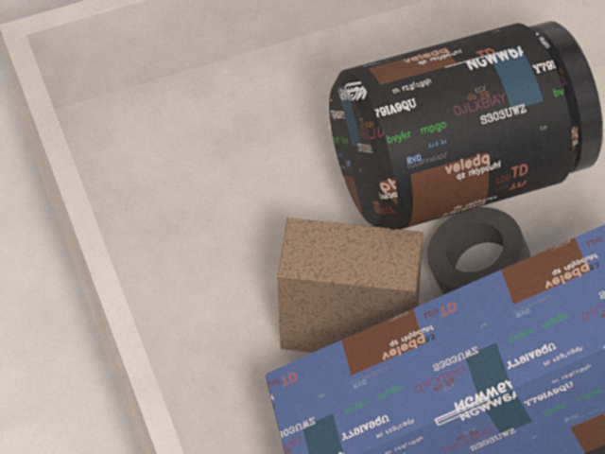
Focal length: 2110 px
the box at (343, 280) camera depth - 107 centimeters
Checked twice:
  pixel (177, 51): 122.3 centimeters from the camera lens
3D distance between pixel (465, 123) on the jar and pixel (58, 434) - 27 centimeters
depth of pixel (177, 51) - 122.3 centimeters
